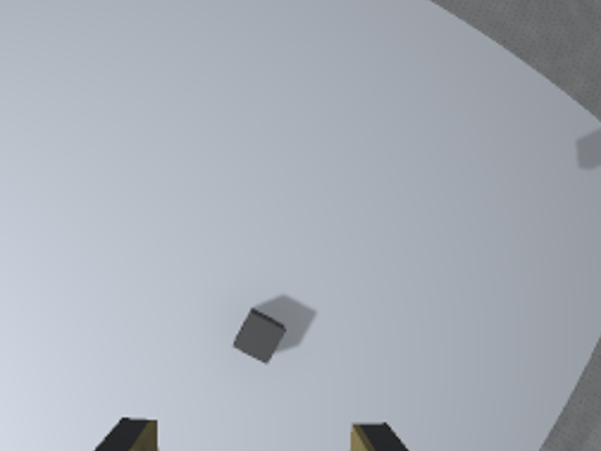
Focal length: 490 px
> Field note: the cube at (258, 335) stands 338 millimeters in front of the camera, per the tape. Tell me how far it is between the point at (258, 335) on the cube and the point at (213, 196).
109 millimeters
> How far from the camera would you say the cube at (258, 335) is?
338 millimeters
